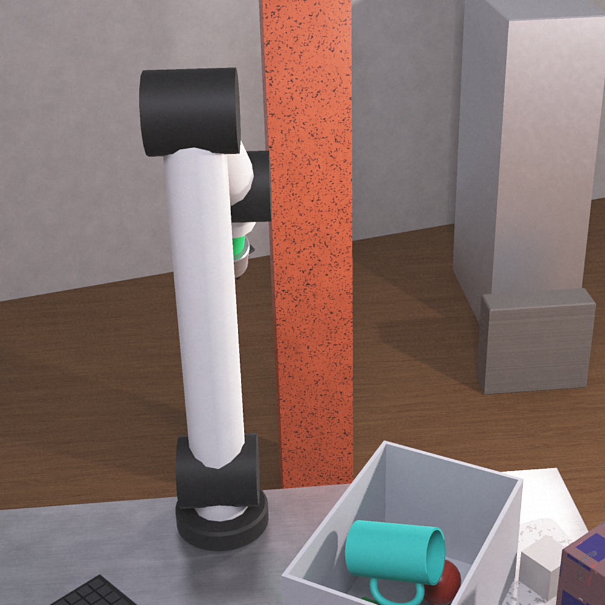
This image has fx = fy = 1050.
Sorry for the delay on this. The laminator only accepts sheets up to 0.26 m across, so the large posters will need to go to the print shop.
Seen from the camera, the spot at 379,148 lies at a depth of 4.17 m.
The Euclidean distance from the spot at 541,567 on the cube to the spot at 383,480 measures 0.24 m.
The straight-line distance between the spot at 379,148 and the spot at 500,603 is 2.94 m.
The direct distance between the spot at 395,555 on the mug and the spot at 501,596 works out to 0.22 m.
